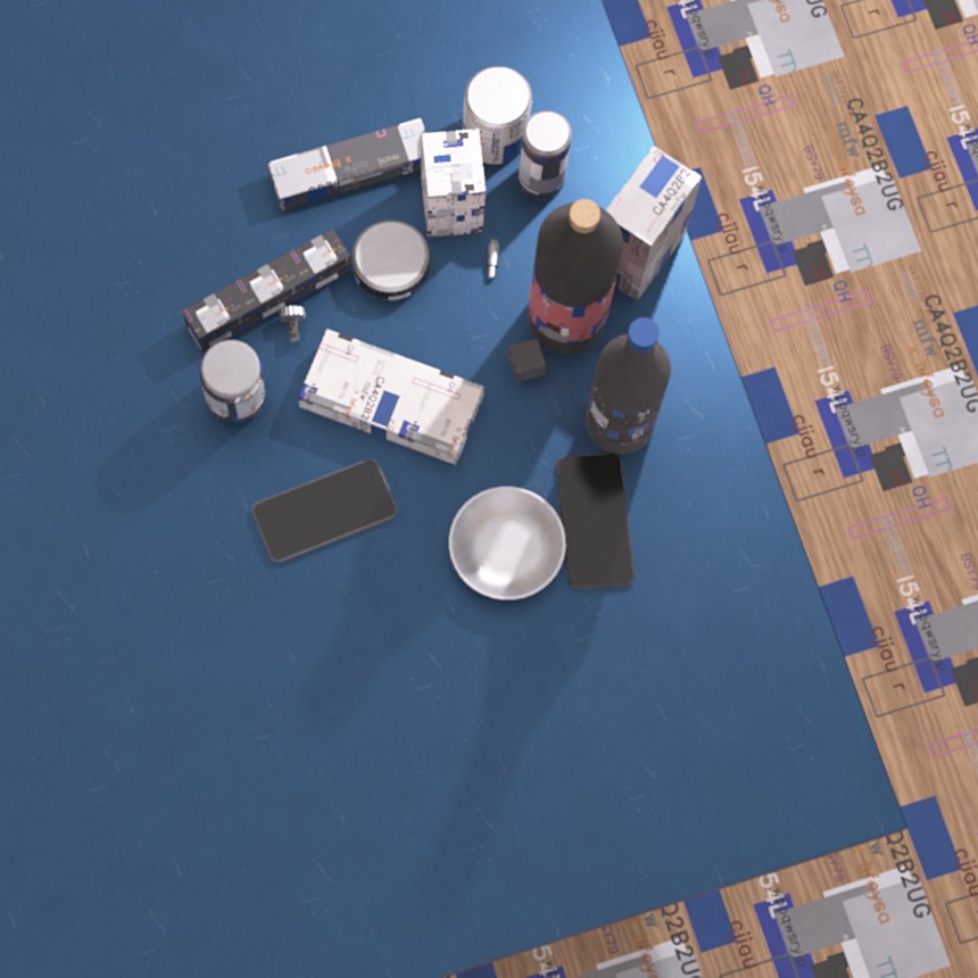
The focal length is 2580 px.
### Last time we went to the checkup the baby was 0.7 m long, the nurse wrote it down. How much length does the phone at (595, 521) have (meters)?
0.15

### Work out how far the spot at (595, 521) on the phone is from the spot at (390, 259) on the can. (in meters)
0.37

